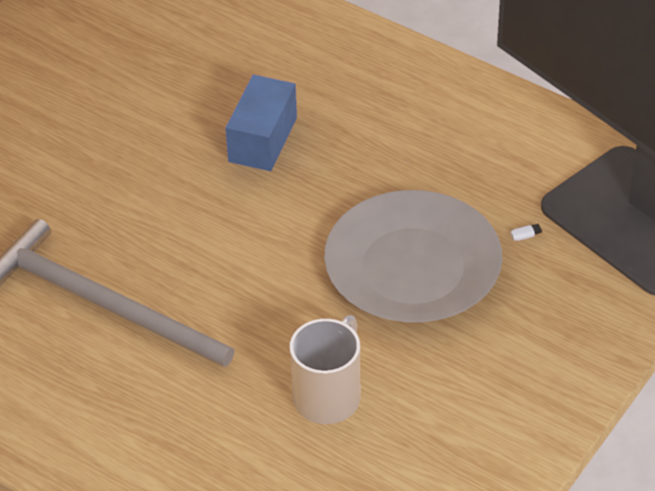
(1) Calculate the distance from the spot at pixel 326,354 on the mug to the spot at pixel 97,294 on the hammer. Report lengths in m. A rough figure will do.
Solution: 0.3 m
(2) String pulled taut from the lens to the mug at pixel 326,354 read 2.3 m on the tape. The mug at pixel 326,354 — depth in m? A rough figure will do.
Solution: 2.3 m
